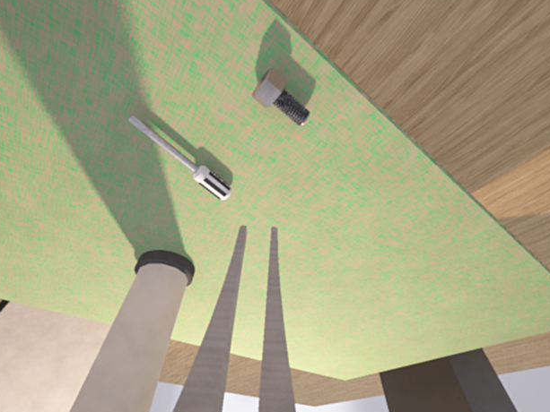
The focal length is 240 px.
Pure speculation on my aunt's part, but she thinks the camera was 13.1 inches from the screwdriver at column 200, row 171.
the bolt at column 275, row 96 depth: 7.4 inches
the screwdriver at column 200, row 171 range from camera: 9.8 inches
